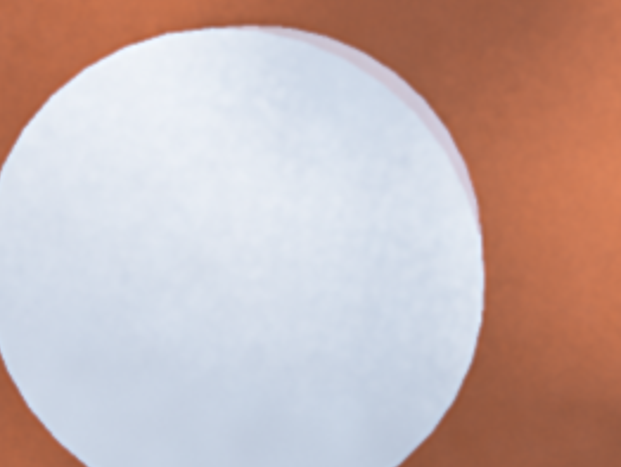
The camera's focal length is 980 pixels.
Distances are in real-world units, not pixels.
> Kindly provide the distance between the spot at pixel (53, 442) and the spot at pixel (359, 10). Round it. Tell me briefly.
Roughly 7 cm.
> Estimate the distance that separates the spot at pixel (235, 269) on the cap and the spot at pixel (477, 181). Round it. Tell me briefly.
It comes to 3 cm.
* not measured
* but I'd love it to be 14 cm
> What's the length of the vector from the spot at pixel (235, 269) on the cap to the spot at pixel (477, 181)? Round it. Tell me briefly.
I get 3 cm.
